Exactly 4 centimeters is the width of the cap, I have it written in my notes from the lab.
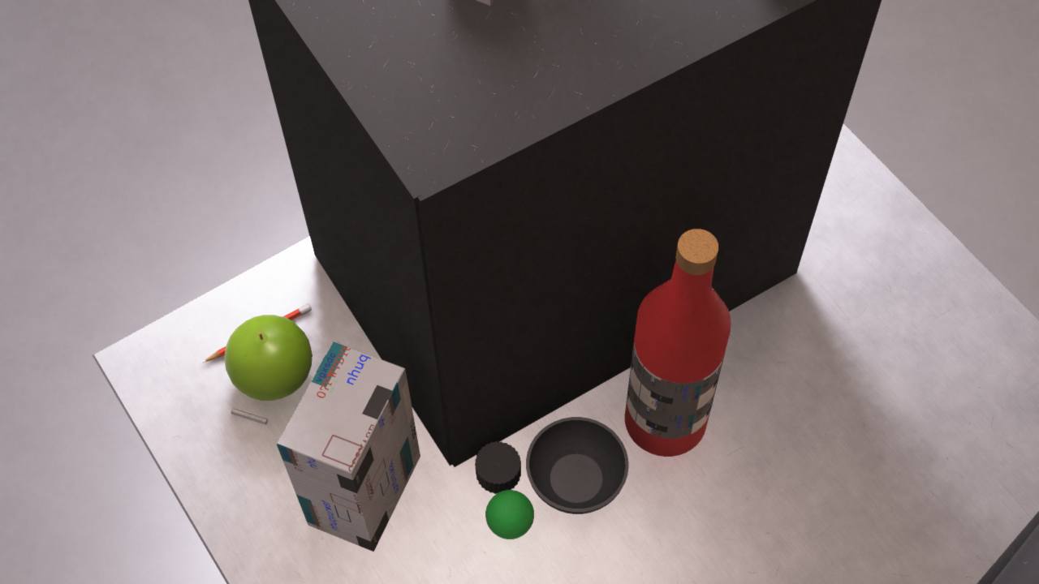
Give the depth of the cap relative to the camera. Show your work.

True size = 4.0 cm (from the question)
Endpoints: (475, 467), (520, 467)
Size in pixels = 520 - 475 = 45 px
Focal length: about 1410 px
Depth = focal length * true size / size in pixels = 1410 * 4.0 / 45 = 125.3 cm
